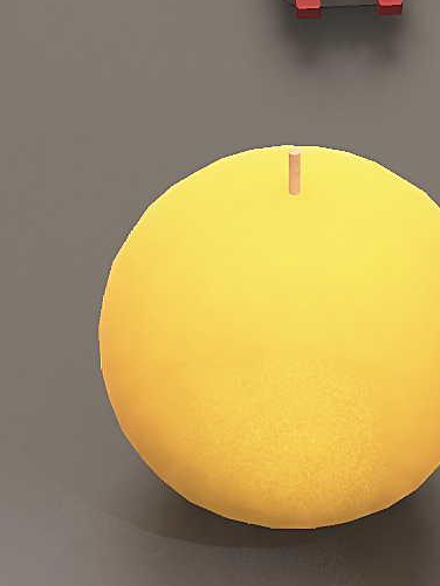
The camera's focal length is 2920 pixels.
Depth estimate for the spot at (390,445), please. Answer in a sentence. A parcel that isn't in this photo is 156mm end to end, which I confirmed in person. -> The camera is separated from the spot at (390,445) by 594mm.
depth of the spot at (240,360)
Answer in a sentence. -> Along the camera's viewing axis, the spot at (240,360) is 585mm out.
